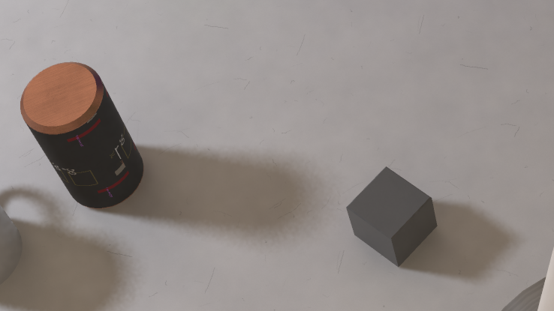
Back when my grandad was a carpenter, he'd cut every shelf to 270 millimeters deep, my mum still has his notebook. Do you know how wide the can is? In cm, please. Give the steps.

Depth ≈ 106.5 cm
Endpoints: (46, 154), (119, 116)
Span in pixels = √((119 - 46)² + (154 - 116)²) = 82 px
Focal length ≈ 1380 px
Actual span = depth × span in pixels / focal length = 106.5 × 82 / 1380 = 6.3 cm
